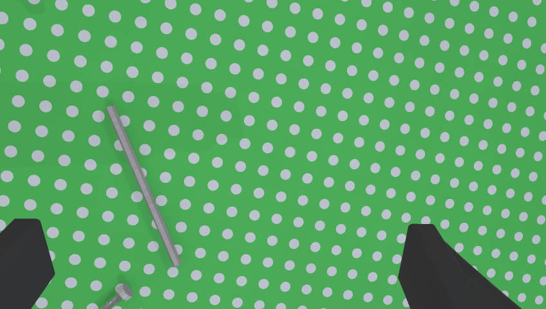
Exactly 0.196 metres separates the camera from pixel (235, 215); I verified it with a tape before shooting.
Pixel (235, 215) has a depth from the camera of 0.196 metres.
